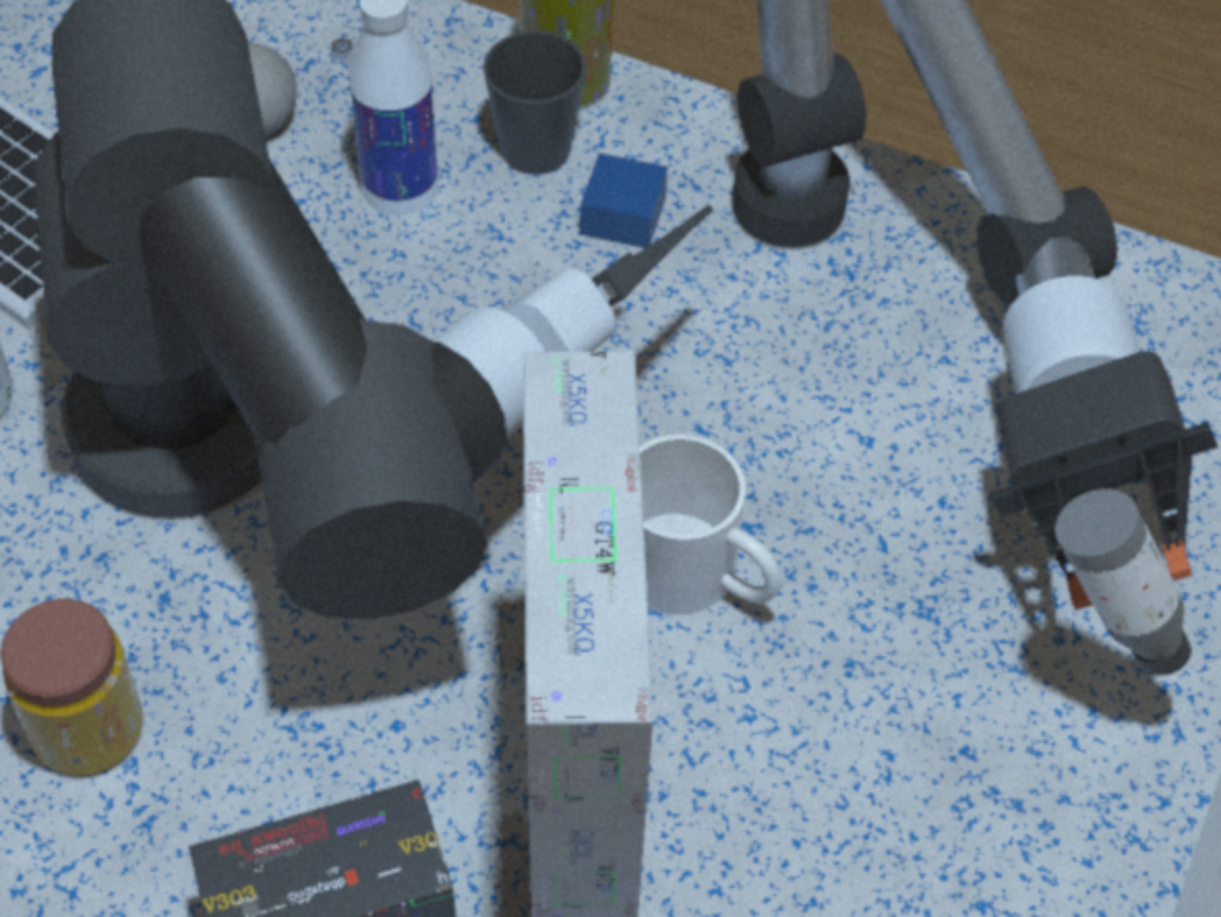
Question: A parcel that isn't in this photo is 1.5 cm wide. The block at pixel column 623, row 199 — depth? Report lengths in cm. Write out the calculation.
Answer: True size ≈ 5.4 cm
Edge pixels: (584, 192), (661, 208)
Size in the image = √((661 - 584)² + (208 - 192)²) = 79 px
Focal length ≈ 2050 px
Depth = focal length × true size / size in the image = 2050 × 5.4 / 79 = 140.1 cm
